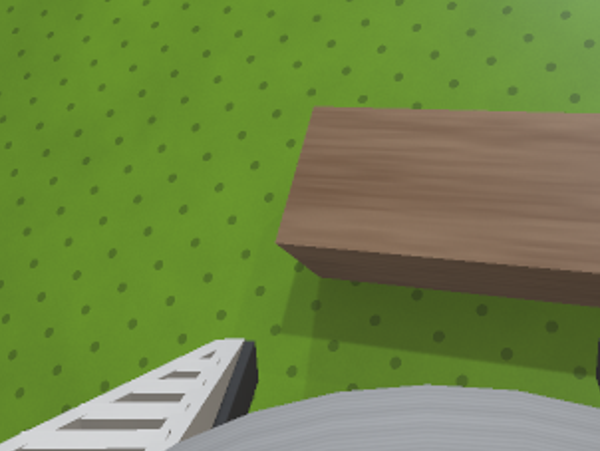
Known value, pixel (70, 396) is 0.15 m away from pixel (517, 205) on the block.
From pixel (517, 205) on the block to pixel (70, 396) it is 0.15 m.
